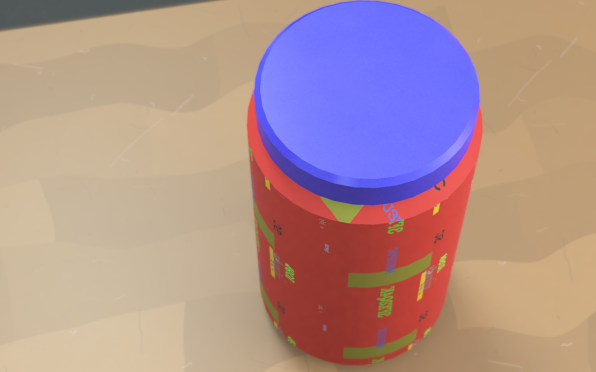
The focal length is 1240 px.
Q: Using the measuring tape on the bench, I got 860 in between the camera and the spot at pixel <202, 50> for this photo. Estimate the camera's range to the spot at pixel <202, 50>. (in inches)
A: I think there's been a mix-up: it looks like 22.8 in, not 860 in.
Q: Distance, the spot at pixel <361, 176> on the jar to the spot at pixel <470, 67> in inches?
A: 2.1 in.
